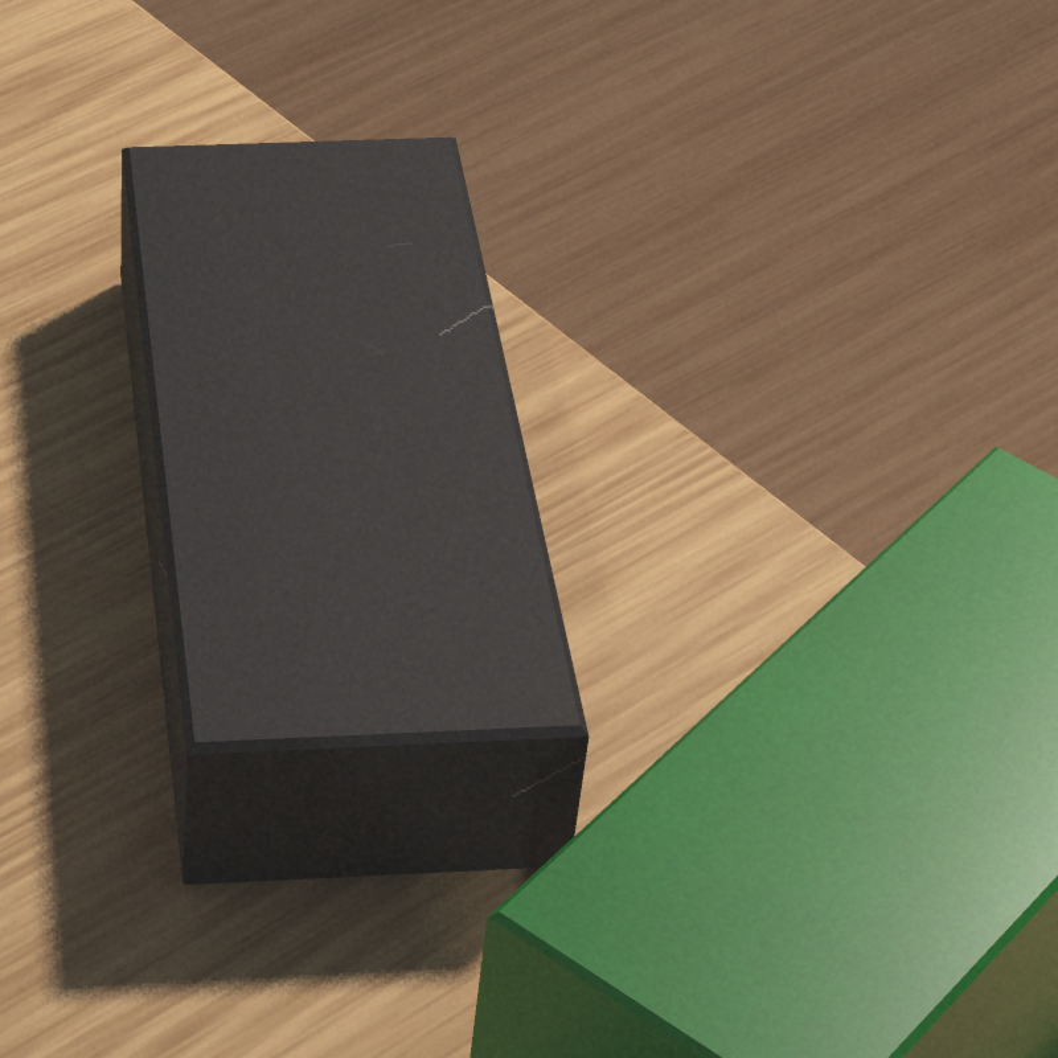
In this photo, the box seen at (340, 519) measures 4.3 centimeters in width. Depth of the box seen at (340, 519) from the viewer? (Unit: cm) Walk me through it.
Real span ≈ 4.3 cm, as given
Opposite edges: (147, 526), (533, 486)
Span in pixels = √((533 − 147)² + (526 − 486)²) = 388 px
Focal length ≈ 3470 px
Depth = focal length × real span / span in pixels = 3470 × 4.3 / 388 = 38.5 cm
